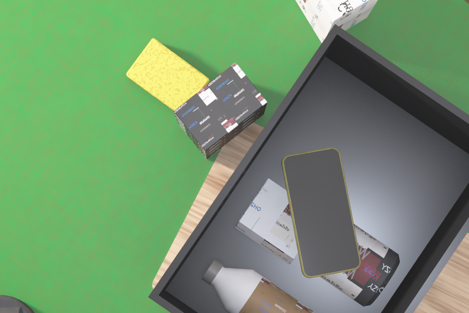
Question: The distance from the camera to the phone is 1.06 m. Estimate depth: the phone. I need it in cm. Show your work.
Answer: Depth ≈ 106.0 cm (your figure)
There's nothing to calculate: the depth is 106.0 cm.
